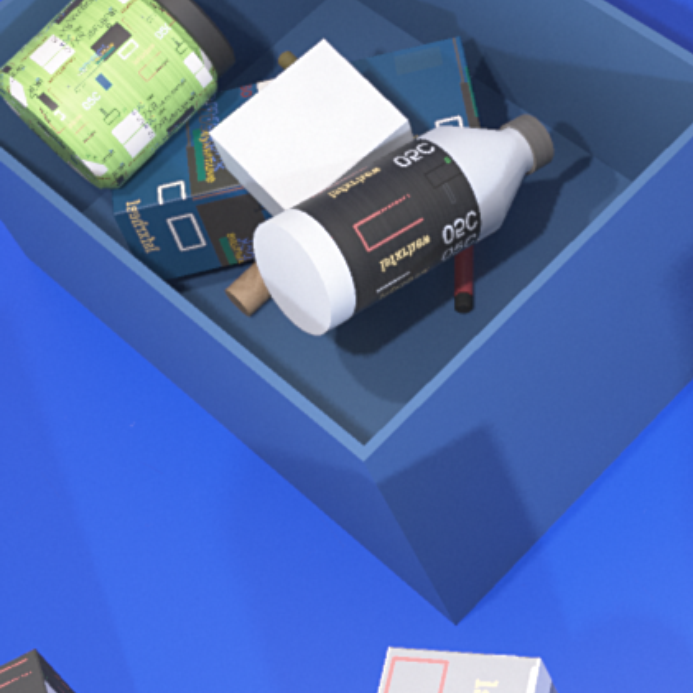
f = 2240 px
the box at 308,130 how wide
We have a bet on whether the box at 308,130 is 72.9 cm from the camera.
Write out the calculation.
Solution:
Depth ≈ 116.8 cm
Edges: (246, 188), (372, 85)
Span in the image = √((372 − 246)² + (188 − 85)²) = 163 px
True span = depth × span in the image ÷ focal length = 116.8 × 163 ÷ 2240 = 8.5 cm
